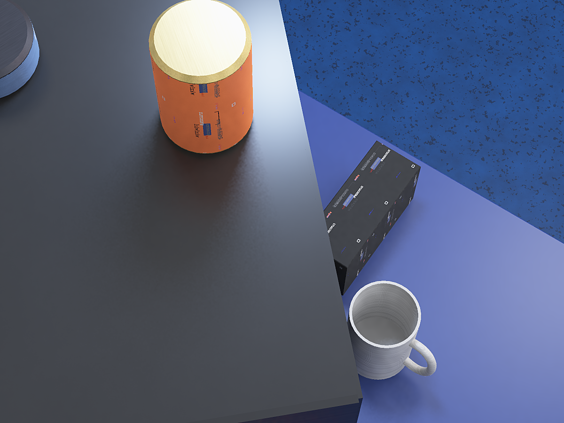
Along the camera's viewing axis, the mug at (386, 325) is 1.386 m out.
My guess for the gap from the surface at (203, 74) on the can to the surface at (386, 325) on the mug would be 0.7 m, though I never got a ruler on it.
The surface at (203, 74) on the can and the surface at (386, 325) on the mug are 0.638 m apart.
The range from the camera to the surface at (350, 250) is 1.339 m.
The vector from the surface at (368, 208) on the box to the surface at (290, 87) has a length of 0.44 m.
